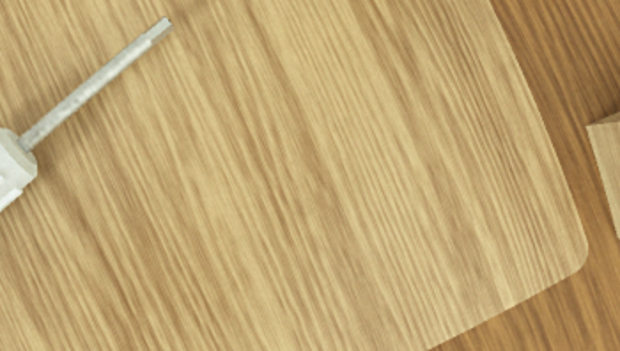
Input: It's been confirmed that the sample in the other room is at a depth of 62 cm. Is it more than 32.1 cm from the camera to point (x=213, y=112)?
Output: No.
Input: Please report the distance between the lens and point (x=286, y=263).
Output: The z-distance from the camera to point (x=286, y=263) is 26.5 cm.
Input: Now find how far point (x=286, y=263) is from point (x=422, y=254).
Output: From point (x=422, y=254) to point (x=286, y=263) it is 5.2 cm.
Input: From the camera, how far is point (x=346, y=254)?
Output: Relative to the camera, point (x=346, y=254) sits at a depth of 26.8 cm.
